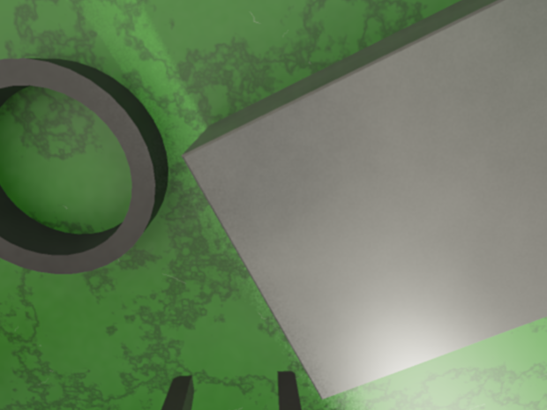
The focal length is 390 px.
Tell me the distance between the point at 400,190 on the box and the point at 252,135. Close to 52 millimetres.
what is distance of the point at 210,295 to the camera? It's roughly 219 millimetres from the lens.
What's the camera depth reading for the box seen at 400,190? The camera is 130 millimetres from the box seen at 400,190.
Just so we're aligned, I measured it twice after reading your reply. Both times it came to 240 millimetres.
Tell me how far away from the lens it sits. 240 millimetres.
